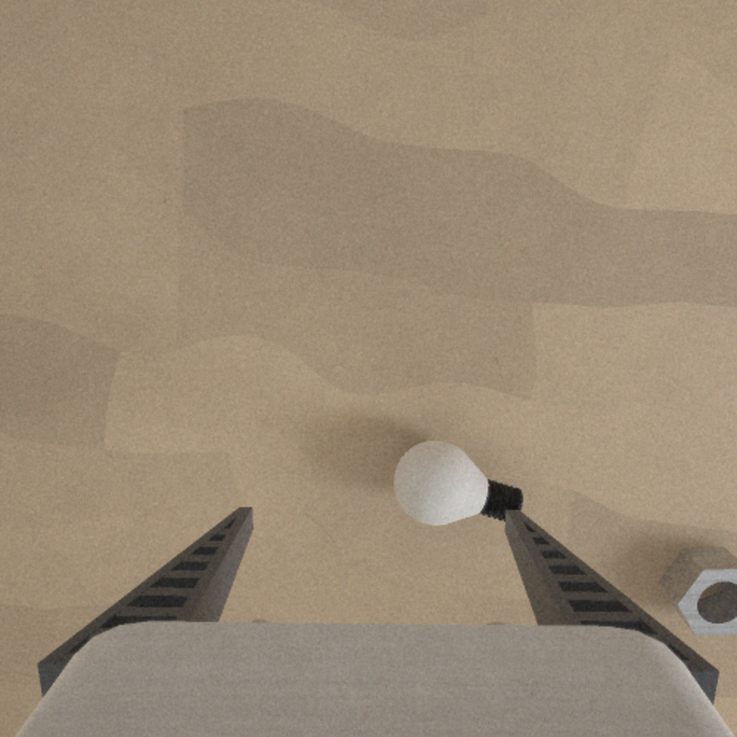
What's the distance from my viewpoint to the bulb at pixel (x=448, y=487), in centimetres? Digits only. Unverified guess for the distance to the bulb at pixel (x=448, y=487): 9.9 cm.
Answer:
17.1
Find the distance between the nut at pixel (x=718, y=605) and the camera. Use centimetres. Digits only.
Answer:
20.3
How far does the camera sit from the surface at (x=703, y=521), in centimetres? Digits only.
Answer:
20.1
